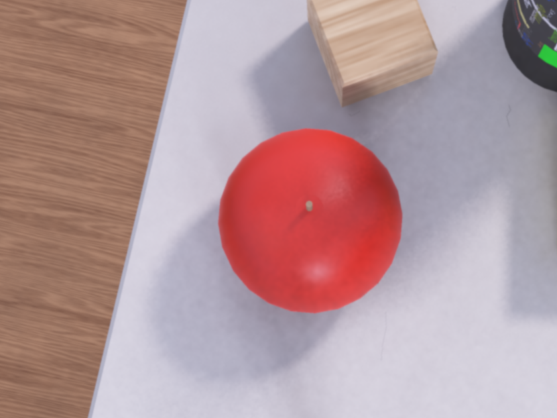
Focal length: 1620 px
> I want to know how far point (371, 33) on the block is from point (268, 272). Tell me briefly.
Straight-line distance, point (371, 33) on the block to point (268, 272): 11.2 cm.
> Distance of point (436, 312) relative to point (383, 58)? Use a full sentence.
The segment joining point (383, 58) and point (436, 312) has a length of 11.4 cm.
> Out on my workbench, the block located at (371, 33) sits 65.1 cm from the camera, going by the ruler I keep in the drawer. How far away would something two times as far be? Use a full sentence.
That comes to 130.2 cm.
